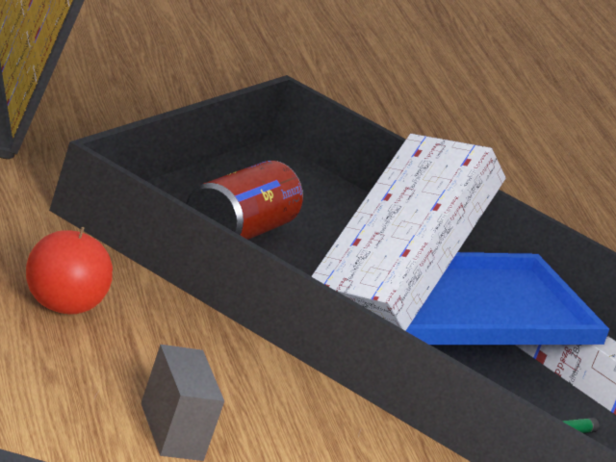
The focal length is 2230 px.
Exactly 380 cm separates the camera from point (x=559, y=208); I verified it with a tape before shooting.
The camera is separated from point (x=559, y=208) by 380 cm.
